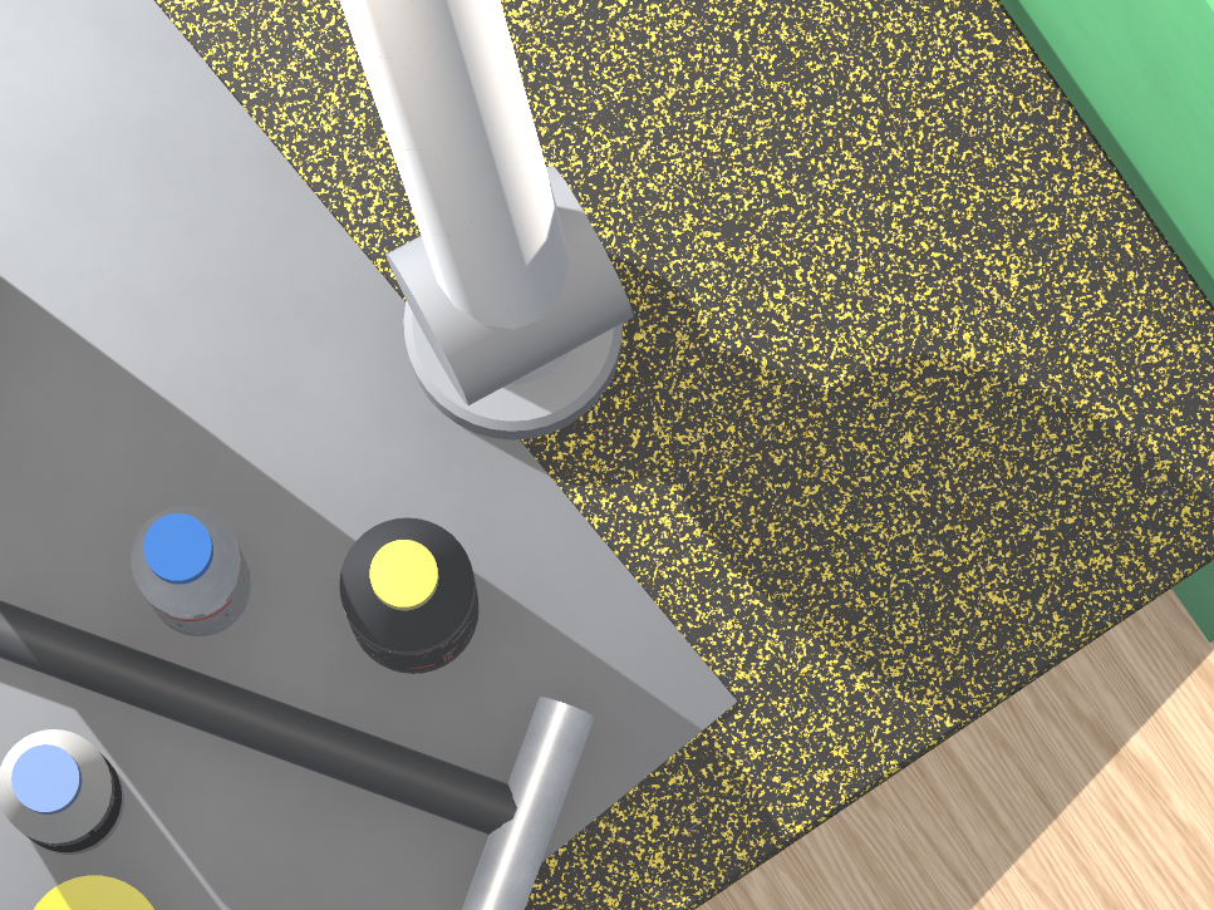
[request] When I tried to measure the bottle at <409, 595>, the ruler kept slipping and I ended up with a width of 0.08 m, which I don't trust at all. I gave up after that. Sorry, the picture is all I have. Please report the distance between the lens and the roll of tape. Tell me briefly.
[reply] Estimated at 2.58 m.
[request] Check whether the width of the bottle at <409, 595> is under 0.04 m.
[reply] No
